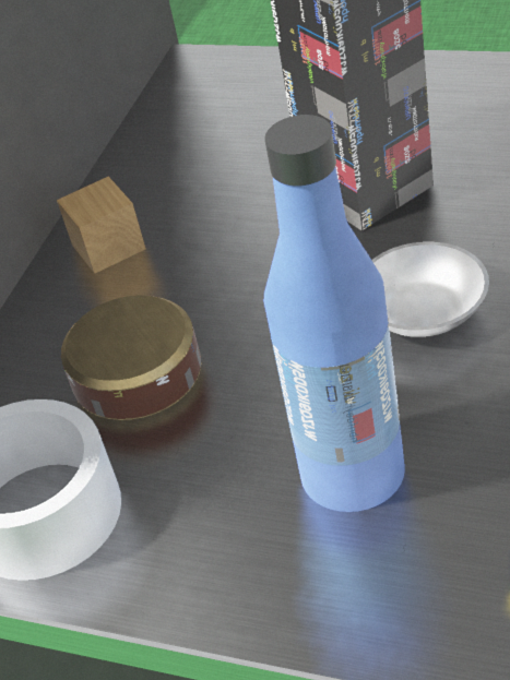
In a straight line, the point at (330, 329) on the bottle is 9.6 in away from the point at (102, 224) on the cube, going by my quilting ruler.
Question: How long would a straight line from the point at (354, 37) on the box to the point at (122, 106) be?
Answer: 9.2 in

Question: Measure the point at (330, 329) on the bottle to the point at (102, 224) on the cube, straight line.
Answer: 9.6 in

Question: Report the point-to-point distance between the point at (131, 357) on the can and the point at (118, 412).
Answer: 1.1 in

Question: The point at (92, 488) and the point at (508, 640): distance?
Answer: 7.3 in

